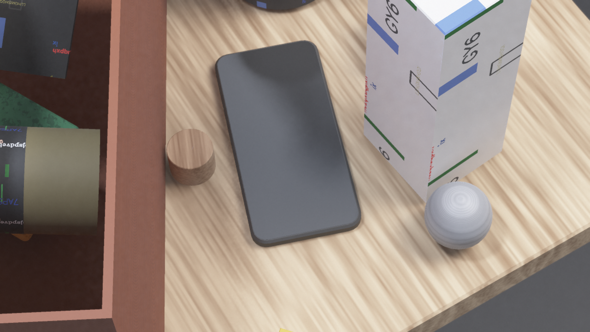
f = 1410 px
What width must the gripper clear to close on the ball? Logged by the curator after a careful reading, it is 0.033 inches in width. I think there's been a mix-up: it looks like 1.6 inches, not 0.033 inches.
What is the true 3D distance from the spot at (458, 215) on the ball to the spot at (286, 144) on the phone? Approx. 5.2 inches
